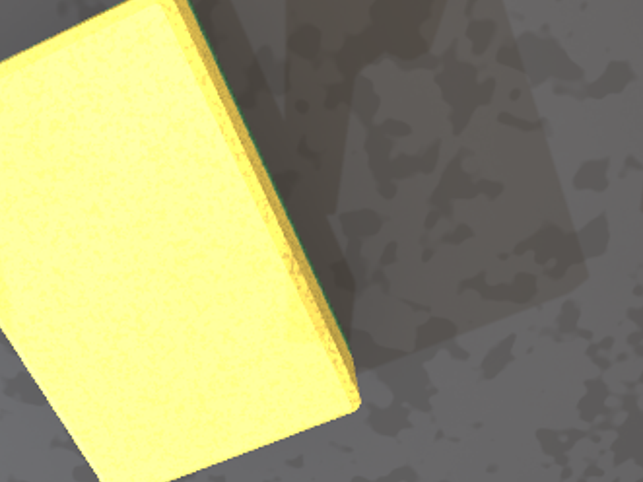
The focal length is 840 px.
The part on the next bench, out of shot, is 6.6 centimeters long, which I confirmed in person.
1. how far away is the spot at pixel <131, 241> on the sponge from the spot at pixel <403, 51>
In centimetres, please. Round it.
6 centimeters
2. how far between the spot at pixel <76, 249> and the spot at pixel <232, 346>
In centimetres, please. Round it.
3 centimeters
